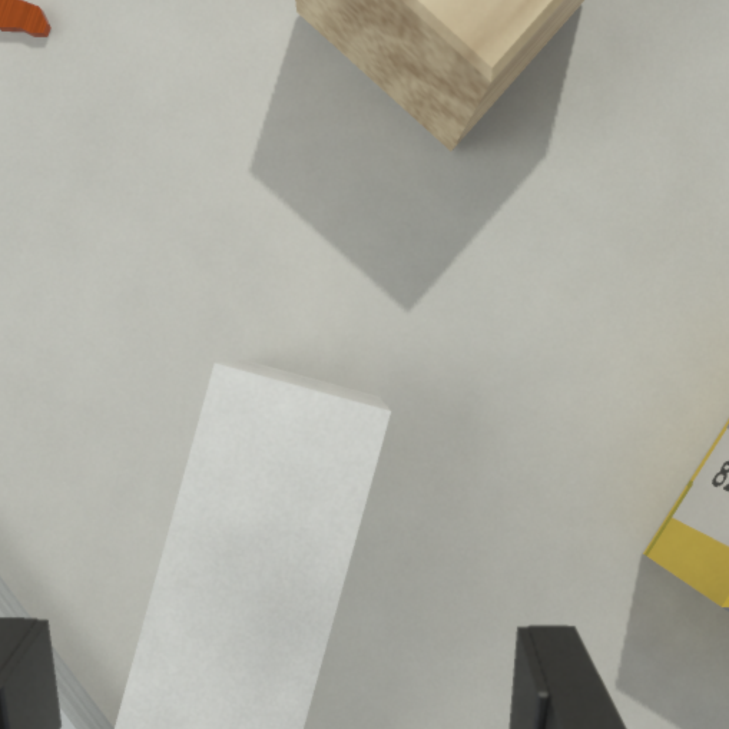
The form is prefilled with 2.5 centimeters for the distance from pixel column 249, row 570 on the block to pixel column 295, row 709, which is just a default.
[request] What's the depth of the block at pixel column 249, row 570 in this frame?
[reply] 14.4 centimeters
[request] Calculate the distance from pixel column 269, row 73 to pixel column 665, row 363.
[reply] 12.5 centimeters
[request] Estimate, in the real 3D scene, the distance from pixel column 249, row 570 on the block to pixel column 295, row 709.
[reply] 2.9 centimeters
